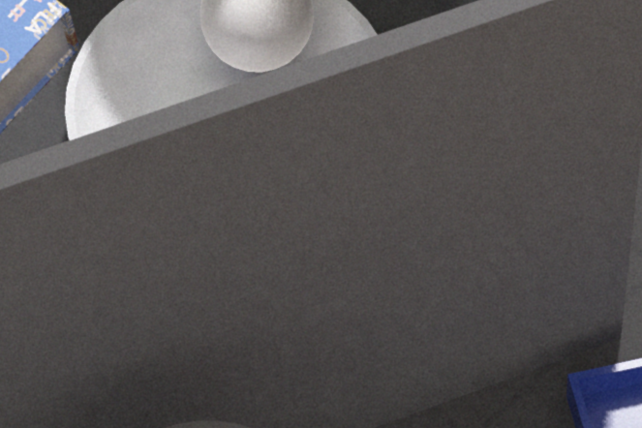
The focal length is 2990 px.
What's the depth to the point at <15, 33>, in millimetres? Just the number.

884

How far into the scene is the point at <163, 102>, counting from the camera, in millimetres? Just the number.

1057

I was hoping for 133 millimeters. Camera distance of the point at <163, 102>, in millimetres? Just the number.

1057

